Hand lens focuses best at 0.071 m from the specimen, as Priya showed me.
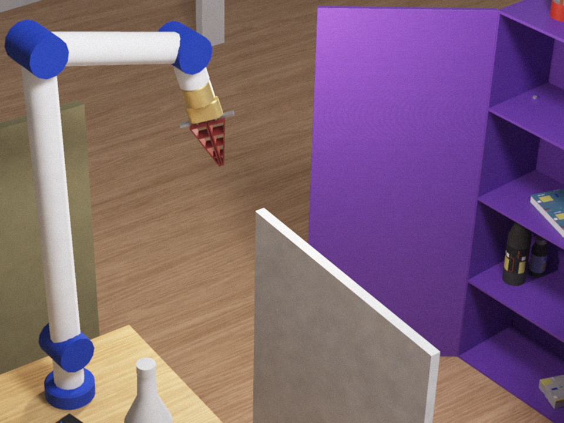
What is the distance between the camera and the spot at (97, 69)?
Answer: Around 5.03 m.
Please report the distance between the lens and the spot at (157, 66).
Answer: It's about 5.06 m away.
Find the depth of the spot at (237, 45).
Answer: The spot at (237, 45) sits about 5.23 m away.
